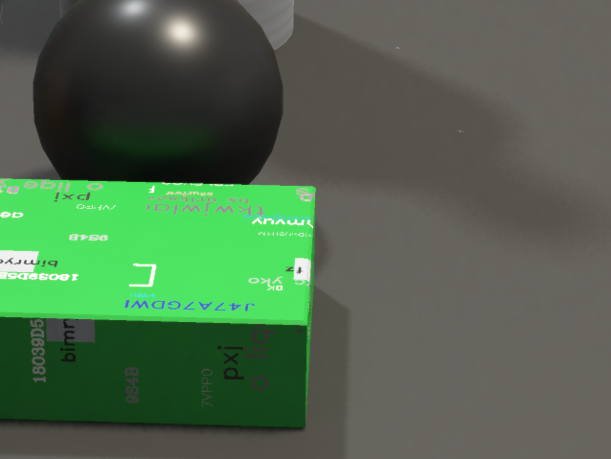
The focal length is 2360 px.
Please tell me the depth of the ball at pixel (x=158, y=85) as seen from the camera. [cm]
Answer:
59.4
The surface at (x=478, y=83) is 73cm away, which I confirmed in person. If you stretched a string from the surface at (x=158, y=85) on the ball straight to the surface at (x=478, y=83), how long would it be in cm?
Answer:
16.2
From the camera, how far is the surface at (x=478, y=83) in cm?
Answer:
73
